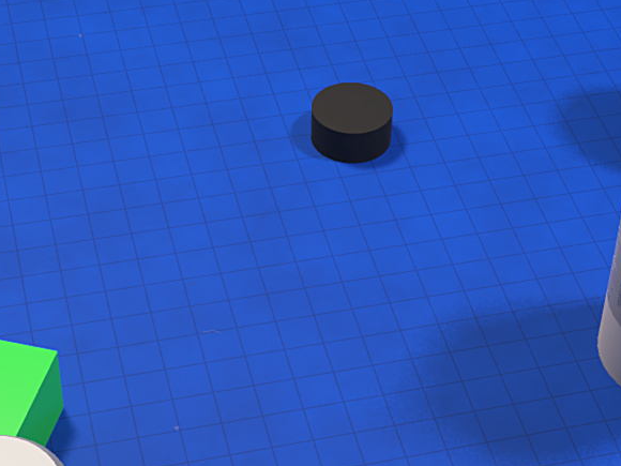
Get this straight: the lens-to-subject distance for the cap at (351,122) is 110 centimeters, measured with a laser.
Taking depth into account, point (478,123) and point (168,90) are 21 centimeters apart.
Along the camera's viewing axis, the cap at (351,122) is 110 centimeters out.
